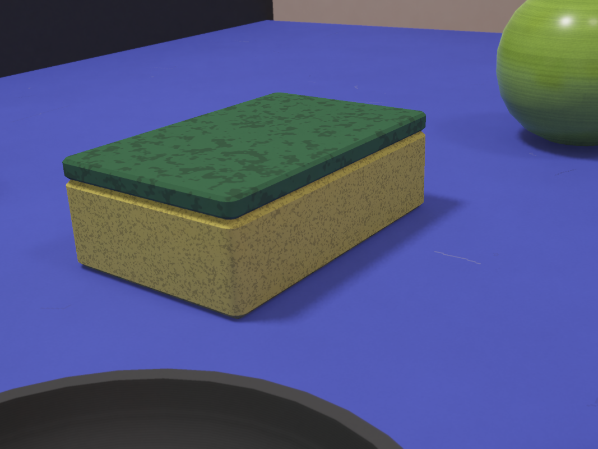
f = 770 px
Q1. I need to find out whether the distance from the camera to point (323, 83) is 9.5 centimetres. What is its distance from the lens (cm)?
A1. approximately 47.2 centimetres

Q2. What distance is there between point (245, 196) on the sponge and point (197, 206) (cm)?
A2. approximately 1.3 centimetres

